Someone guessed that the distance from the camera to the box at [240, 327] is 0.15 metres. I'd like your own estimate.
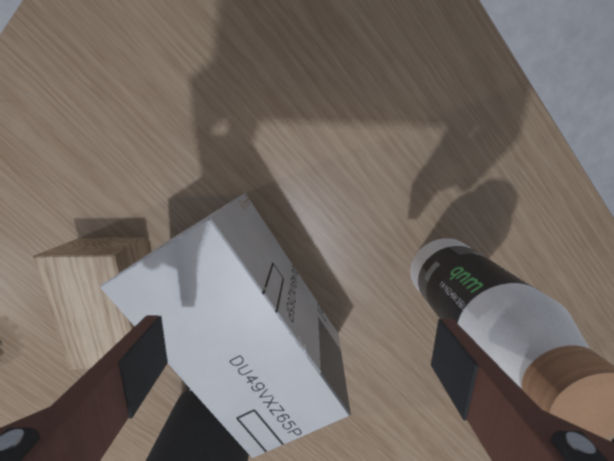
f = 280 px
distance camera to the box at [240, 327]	0.136 metres.
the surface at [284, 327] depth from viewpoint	0.135 metres.
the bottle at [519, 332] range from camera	0.111 metres.
